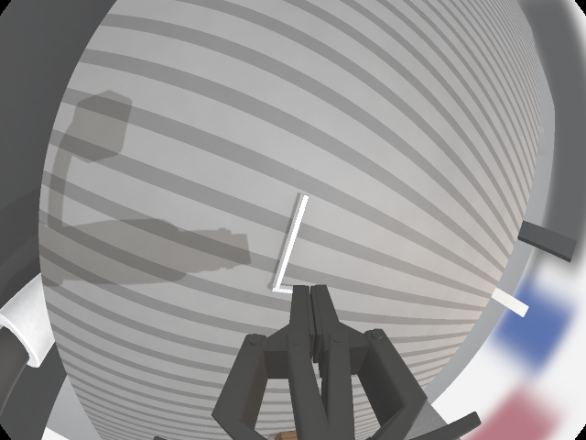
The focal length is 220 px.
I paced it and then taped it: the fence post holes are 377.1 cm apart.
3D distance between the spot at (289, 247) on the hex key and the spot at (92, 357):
25.2 cm
